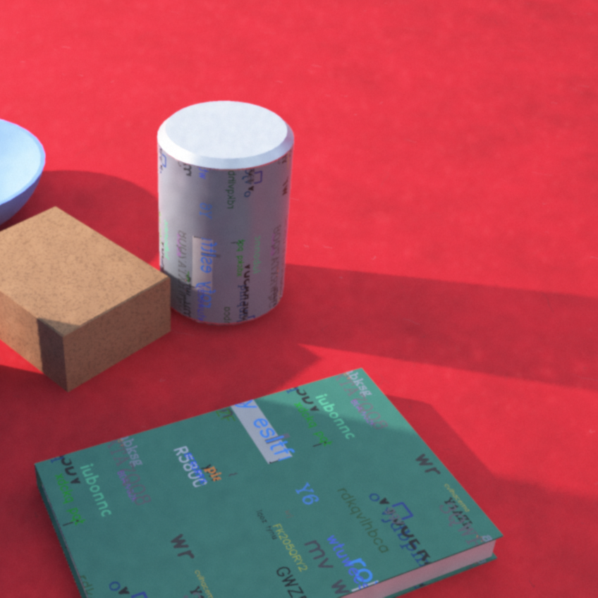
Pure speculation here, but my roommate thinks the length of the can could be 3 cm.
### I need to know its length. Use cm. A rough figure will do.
Roughly 13 cm.

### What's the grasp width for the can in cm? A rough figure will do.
Around 7 cm, I'd say.

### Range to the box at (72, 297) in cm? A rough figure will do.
That's 54 cm.

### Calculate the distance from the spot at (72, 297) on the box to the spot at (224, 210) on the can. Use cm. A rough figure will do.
They're about 9 cm apart.

